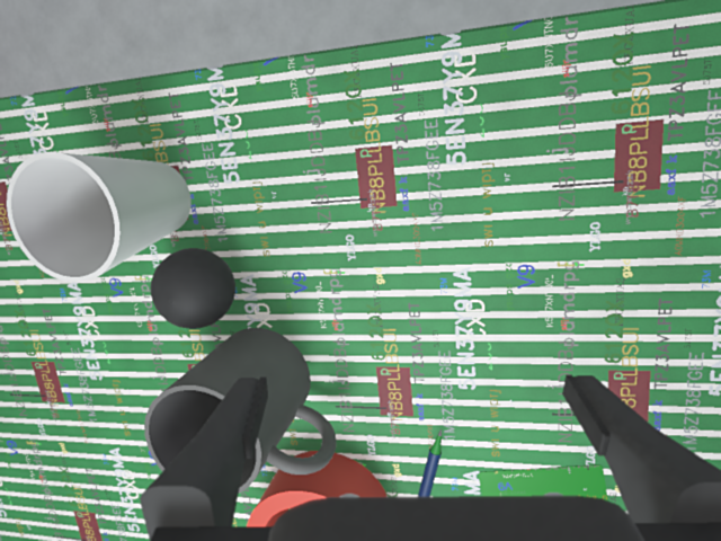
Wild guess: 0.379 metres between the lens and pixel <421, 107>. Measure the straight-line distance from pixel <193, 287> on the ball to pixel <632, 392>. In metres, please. 0.296 metres.
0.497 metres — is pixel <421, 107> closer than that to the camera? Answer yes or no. Yes.
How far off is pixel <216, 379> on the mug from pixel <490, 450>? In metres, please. 0.202 metres.
